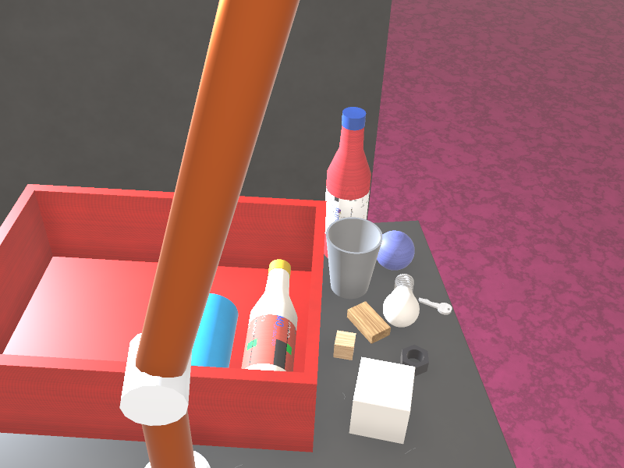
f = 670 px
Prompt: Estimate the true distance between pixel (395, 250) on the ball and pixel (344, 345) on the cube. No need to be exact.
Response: Approximately 17 centimeters.

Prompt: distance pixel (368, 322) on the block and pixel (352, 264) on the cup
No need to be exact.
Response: Approximately 8 centimeters.

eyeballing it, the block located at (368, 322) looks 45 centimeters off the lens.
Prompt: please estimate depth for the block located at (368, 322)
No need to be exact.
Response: Approximately 87 centimeters.

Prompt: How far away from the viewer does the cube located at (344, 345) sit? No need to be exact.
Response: Approximately 83 centimeters.

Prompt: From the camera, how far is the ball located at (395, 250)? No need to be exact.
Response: Approximately 93 centimeters.

